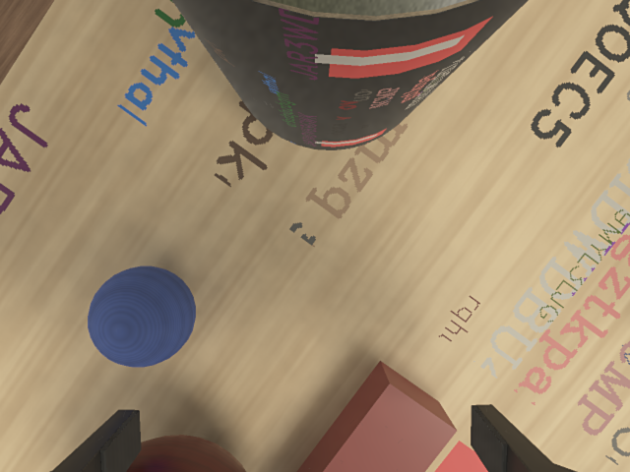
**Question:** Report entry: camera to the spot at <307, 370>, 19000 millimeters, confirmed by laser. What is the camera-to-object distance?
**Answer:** It looks closer to 153 millimeters, so I'd double-check that 19000 millimeters.

